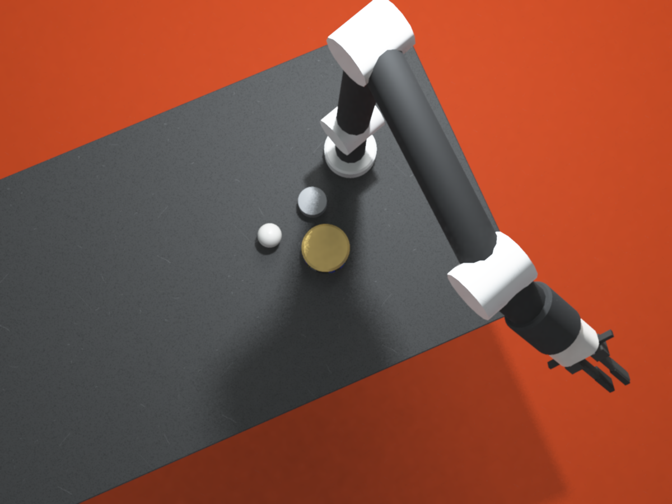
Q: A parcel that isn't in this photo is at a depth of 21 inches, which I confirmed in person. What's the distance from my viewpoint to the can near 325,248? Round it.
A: 60 inches
